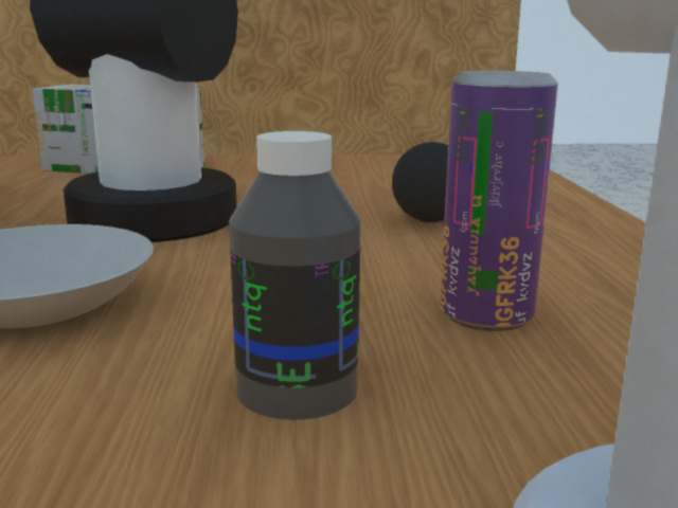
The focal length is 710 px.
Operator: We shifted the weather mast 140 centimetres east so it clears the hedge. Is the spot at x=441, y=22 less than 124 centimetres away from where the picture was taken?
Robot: yes
